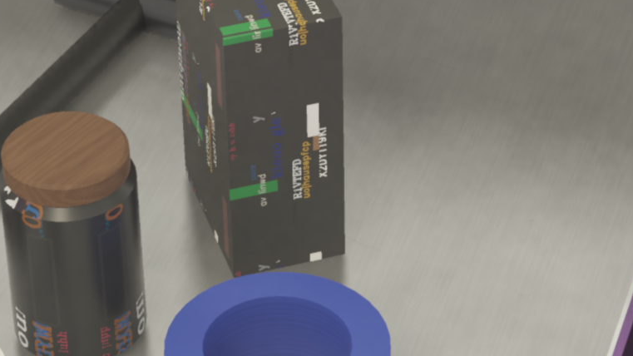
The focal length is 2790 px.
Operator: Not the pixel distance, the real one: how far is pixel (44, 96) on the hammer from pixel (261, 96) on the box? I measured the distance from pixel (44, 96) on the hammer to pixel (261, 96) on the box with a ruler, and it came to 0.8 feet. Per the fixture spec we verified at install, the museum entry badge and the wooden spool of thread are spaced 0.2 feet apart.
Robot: 0.8 feet
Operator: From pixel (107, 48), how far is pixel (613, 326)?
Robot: 1.4 feet
